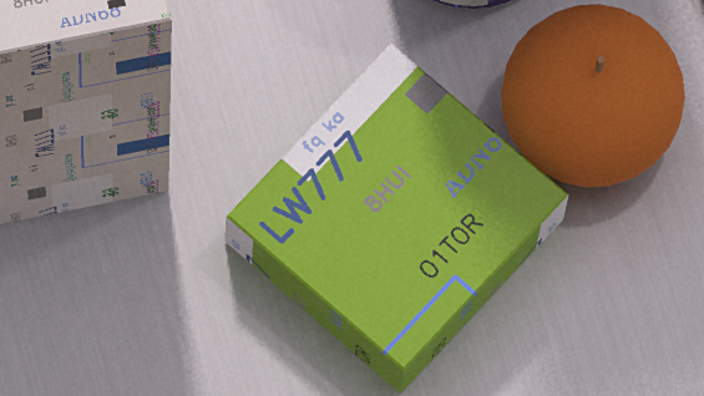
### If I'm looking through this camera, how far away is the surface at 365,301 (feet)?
Roughly 6.7ft from the viewpoint.

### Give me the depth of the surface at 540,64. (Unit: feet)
Roughly 6.7ft.

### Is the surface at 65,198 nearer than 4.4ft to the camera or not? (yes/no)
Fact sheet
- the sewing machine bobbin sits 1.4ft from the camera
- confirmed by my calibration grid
no

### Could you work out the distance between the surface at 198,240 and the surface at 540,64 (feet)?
That's roughly 0.4ft.

